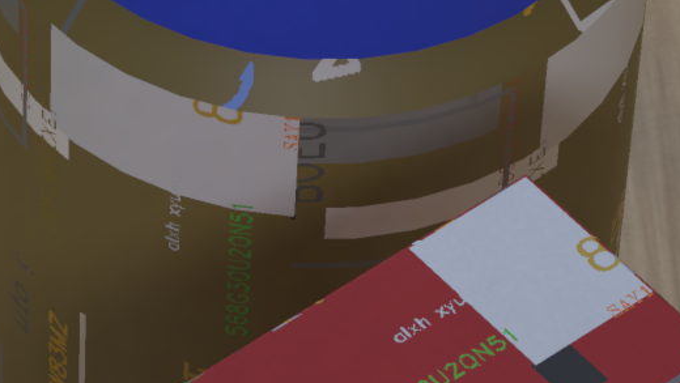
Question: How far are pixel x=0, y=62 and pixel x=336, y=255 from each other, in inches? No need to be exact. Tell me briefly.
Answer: Close to 2in.

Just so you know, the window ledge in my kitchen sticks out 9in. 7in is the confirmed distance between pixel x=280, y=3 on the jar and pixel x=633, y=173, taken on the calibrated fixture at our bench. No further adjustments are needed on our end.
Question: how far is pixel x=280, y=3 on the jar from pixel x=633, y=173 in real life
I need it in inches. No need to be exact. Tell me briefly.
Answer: I'll go with the given 7in.

